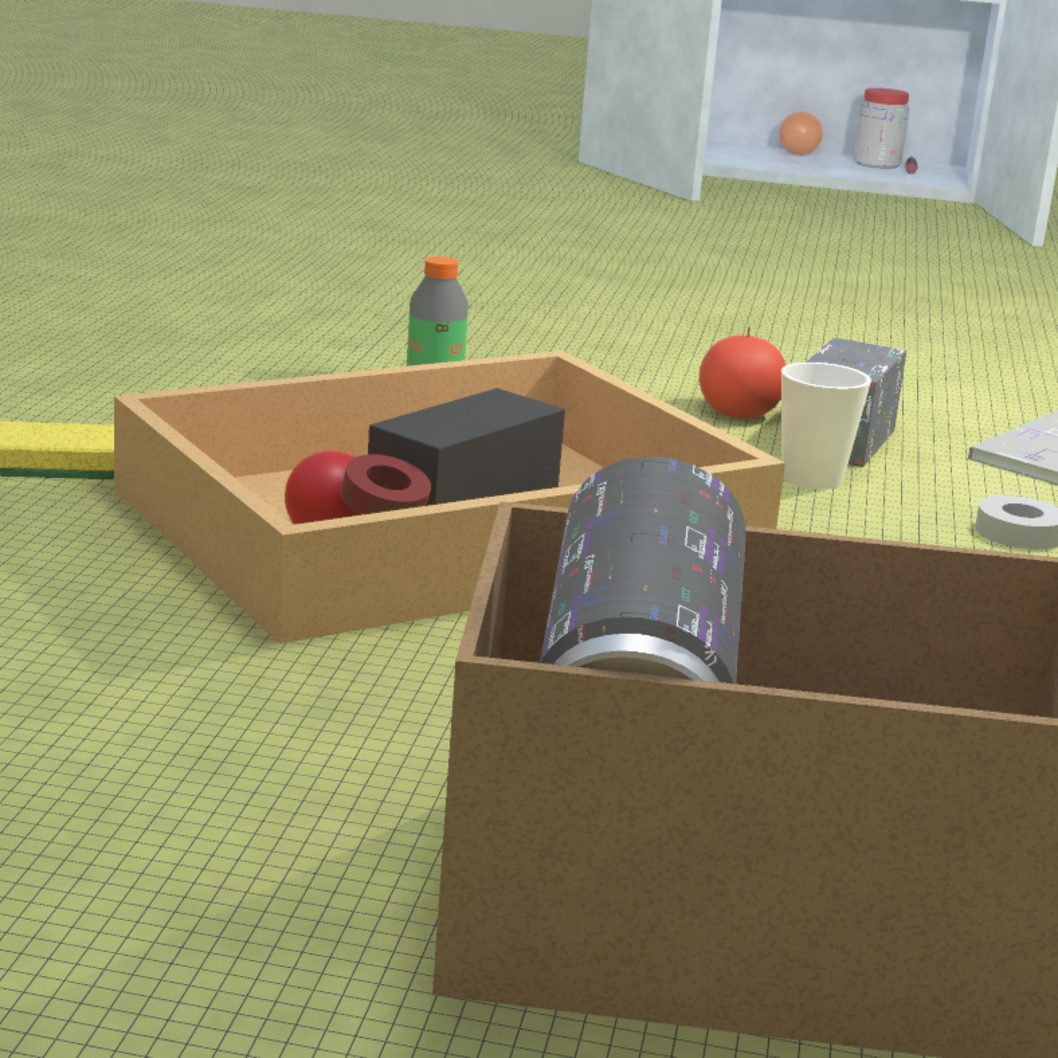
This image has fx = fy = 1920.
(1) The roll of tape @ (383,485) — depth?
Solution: 1349 mm or so.
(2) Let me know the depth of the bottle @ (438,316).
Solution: Looks like 1700 mm.
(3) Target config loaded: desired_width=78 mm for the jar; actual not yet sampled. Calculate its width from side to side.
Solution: I'd estimate 85 mm.
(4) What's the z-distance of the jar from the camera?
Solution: I'd estimate 852 mm.
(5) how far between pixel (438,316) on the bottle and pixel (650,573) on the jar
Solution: It's about 879 mm.
